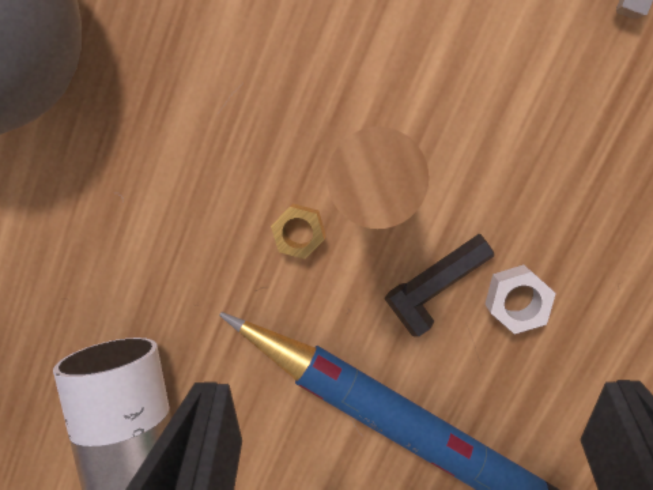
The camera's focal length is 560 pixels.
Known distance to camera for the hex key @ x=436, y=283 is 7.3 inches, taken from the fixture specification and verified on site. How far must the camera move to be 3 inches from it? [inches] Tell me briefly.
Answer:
That comes to 4.3 inches.
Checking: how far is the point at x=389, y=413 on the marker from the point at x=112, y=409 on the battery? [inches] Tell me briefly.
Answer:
It comes to 3.5 inches.
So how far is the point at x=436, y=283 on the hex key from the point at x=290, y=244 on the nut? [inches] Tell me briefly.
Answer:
I get 2 inches.
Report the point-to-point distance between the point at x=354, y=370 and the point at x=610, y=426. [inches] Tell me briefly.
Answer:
It comes to 4.5 inches.
